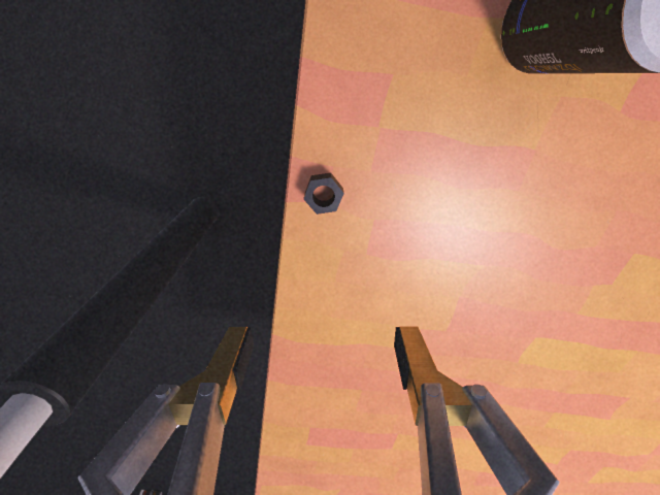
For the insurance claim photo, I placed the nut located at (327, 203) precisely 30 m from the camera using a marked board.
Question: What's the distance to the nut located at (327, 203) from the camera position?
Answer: 30 m can't be right. It looks like about 29.9cm.

